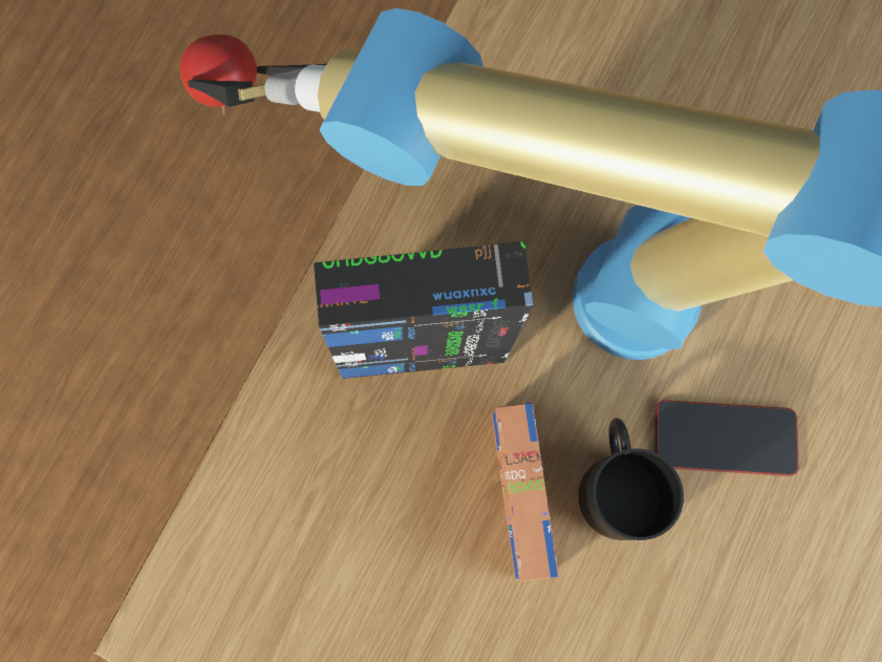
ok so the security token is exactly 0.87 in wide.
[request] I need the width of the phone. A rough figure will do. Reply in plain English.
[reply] Something like 3 in.
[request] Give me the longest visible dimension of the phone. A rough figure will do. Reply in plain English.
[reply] Maybe 6 in.
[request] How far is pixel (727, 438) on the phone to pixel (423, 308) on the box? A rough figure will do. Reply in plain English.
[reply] ~18 in
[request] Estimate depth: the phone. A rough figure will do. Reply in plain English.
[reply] 46 in from the camera.
